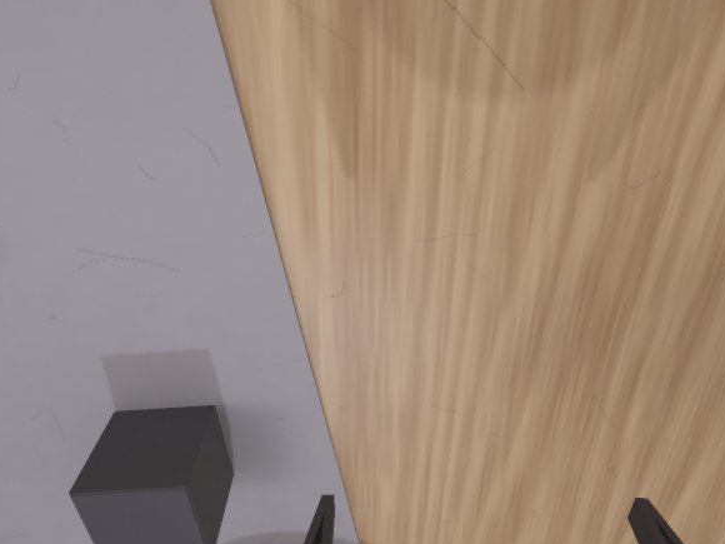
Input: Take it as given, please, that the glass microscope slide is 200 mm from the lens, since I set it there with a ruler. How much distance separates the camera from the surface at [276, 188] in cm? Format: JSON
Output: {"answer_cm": 16.5}
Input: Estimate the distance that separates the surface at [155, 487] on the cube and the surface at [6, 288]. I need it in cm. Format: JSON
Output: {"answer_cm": 8}
